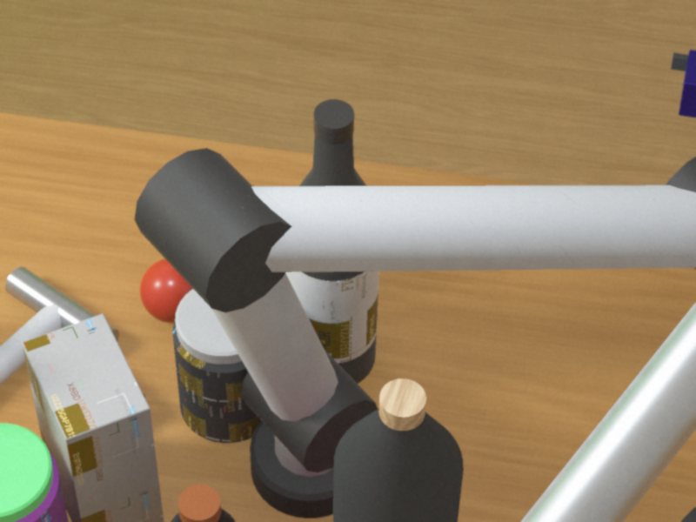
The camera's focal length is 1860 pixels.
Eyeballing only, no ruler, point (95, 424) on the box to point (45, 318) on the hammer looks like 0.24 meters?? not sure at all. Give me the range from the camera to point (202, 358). 1.46 meters
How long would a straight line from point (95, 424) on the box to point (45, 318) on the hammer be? 0.27 meters
